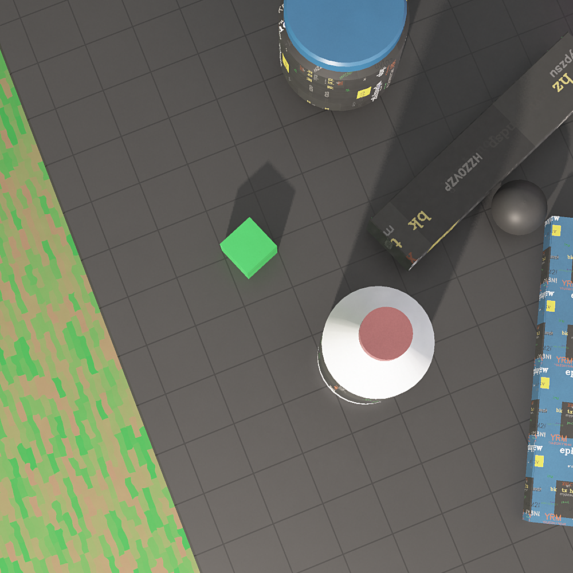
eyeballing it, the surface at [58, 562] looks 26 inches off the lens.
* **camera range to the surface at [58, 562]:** 66 inches
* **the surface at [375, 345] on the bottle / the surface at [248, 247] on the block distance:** 8 inches
